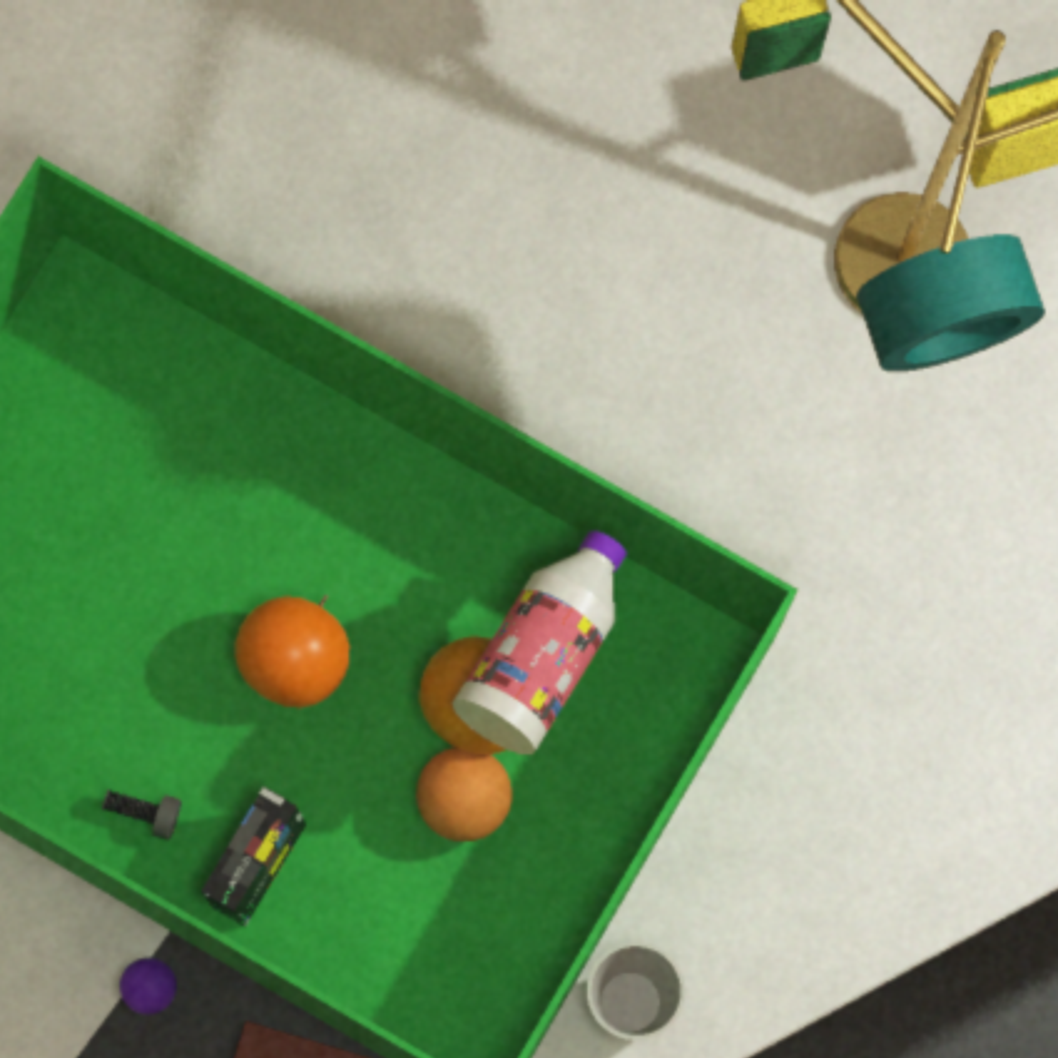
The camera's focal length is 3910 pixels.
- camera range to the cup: 2.74 m
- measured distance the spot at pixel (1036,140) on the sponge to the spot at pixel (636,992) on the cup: 0.65 m
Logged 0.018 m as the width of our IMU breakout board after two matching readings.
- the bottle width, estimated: 0.06 m
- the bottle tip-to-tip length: 0.16 m
